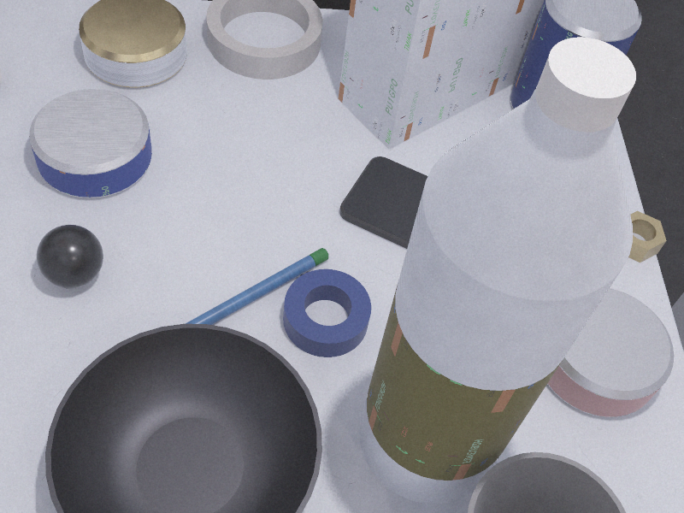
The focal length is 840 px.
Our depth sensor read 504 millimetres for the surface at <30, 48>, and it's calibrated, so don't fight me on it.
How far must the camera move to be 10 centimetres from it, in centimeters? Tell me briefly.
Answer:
It works out to 40.4 centimetres.
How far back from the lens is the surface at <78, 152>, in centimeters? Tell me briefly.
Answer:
The camera is 42.8 centimetres from the surface at <78, 152>.
